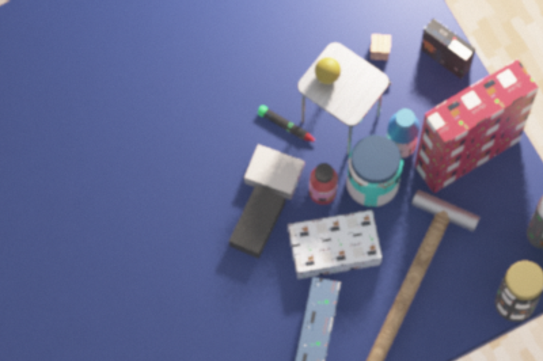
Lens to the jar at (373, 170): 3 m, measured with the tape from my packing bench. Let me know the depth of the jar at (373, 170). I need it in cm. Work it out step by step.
Distance from the camera = 300.0 cm (your figure)
Answer: 300.0 cm
